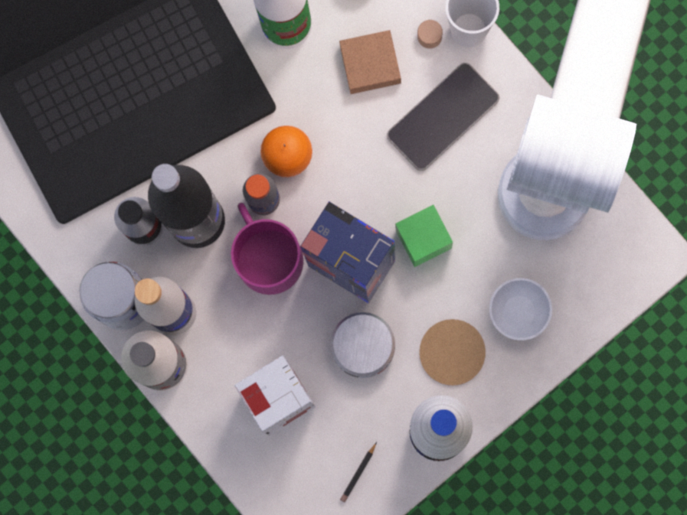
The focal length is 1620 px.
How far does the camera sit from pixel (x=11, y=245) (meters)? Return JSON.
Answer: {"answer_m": 3.04}
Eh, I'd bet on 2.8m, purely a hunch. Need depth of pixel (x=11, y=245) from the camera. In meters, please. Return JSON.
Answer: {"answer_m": 3.04}
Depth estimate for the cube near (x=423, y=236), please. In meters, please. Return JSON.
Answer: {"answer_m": 2.13}
